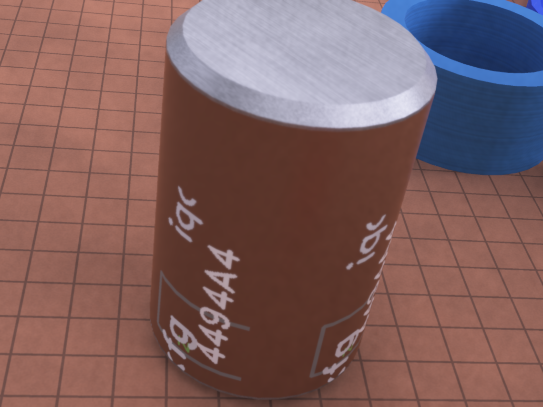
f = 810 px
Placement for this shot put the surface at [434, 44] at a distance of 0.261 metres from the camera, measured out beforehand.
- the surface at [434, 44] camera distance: 0.261 metres.
